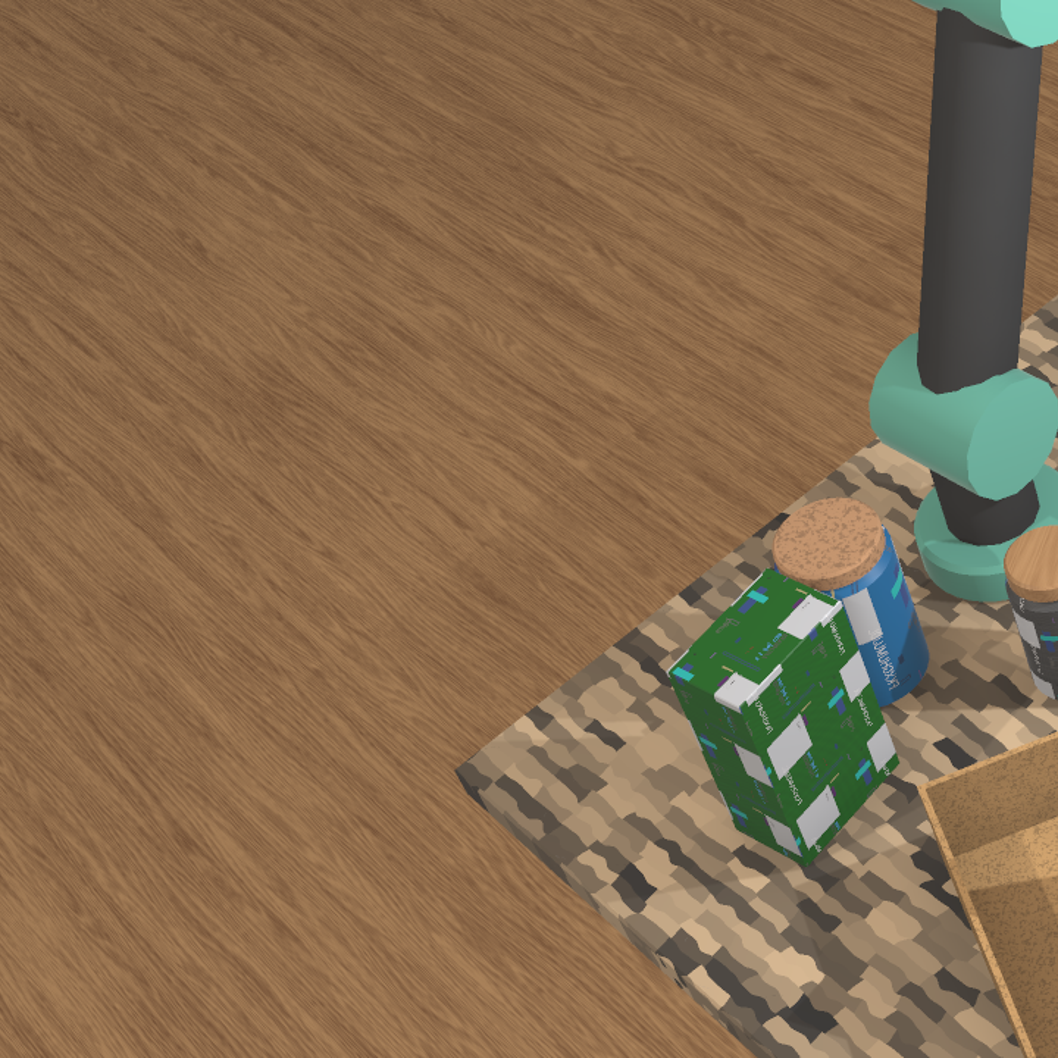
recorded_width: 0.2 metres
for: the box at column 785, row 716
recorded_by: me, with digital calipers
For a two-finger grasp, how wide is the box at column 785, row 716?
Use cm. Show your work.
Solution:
Real span: about 20.0 cm (your figure)
There's nothing to calculate: the width is 20.0 cm.
